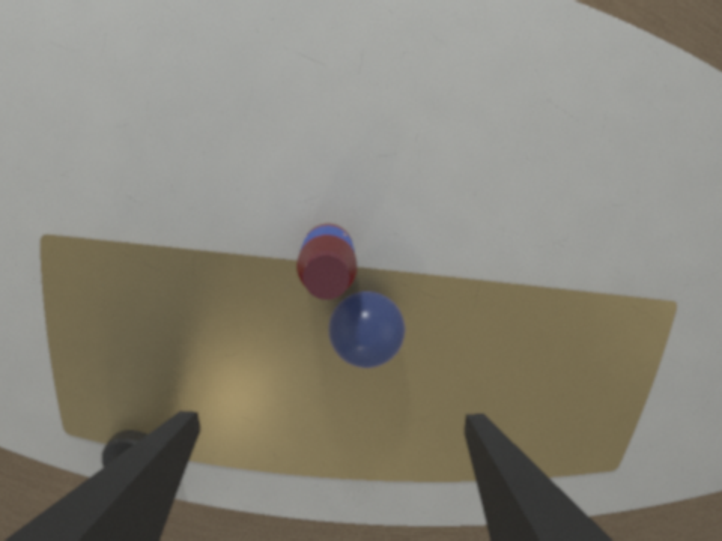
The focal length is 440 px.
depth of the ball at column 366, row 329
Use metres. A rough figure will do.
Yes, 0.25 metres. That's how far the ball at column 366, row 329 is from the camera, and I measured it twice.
0.25 metres
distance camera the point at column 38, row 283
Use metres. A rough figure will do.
0.28 metres
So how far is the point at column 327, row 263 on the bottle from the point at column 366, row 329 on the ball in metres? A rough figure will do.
0.06 metres
